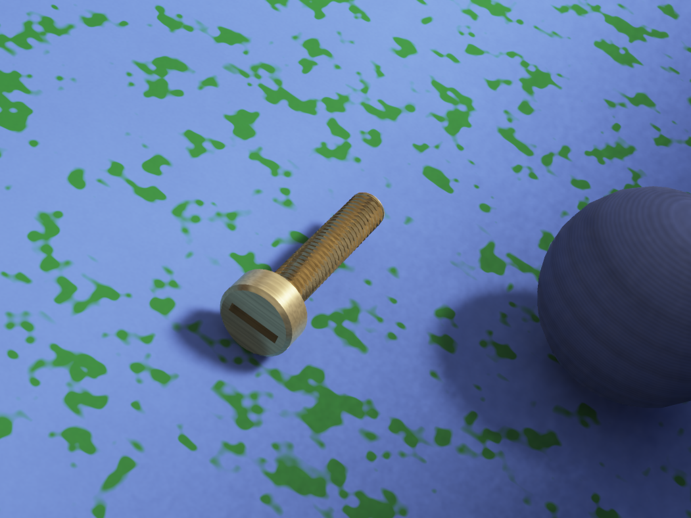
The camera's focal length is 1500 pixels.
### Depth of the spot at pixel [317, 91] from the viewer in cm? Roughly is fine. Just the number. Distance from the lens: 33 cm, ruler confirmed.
33

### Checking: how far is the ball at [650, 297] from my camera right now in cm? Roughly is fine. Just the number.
27

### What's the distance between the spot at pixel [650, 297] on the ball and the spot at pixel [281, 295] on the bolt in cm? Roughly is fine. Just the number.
7

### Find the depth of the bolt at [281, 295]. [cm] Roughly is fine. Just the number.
26

